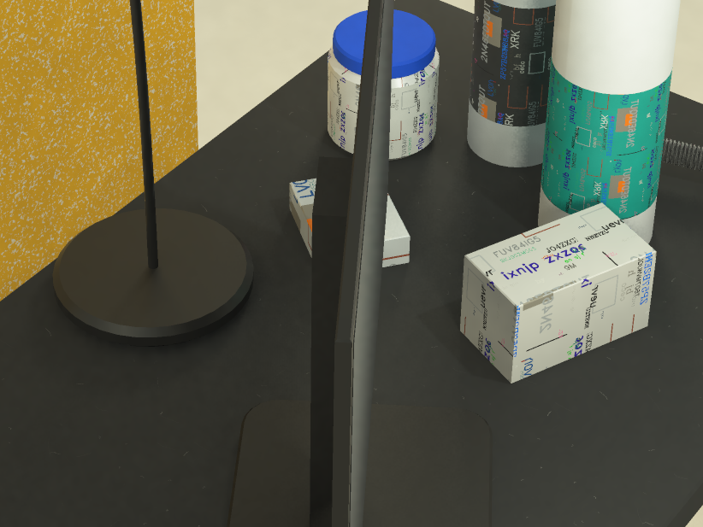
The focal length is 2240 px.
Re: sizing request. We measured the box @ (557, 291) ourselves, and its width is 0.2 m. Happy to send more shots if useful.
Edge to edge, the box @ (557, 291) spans 0.2 m.
